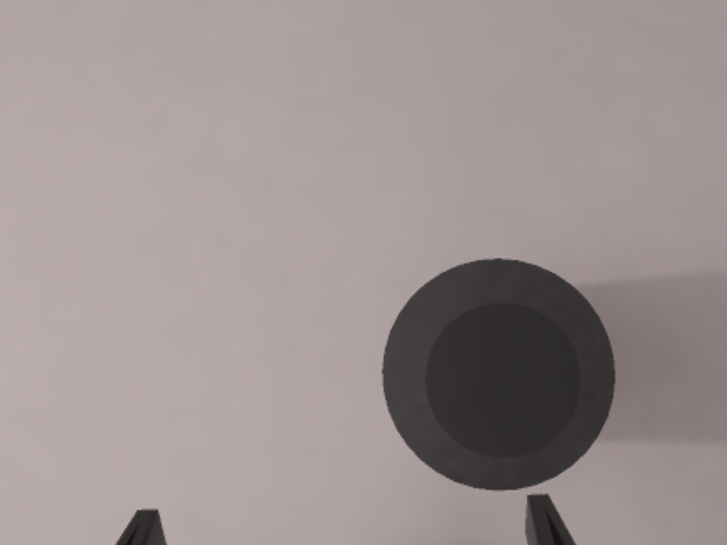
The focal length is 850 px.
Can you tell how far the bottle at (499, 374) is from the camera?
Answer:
About 164 mm.
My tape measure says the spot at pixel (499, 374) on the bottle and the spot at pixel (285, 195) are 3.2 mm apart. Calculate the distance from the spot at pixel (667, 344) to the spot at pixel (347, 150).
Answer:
About 158 mm.
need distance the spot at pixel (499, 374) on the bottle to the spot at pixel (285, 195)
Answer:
3.2 mm can't be right. It looks like about 224 mm.
